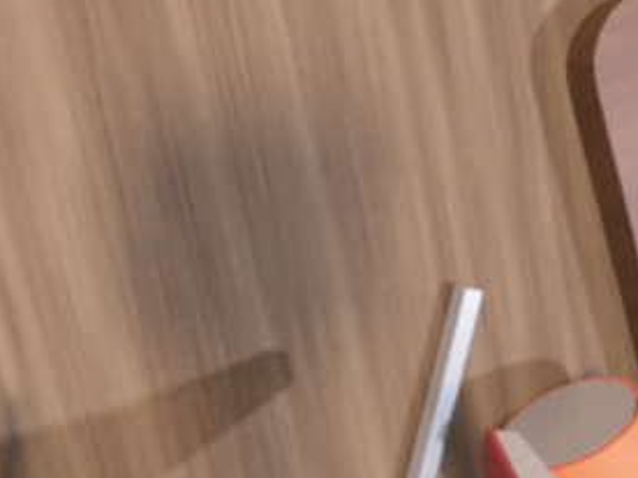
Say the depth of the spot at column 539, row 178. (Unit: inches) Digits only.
6

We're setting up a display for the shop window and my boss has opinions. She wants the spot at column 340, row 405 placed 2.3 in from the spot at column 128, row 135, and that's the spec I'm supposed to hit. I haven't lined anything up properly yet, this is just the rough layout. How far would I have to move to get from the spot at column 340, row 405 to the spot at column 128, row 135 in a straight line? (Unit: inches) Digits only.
2.4

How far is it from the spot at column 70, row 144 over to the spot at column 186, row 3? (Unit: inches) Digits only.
1.2

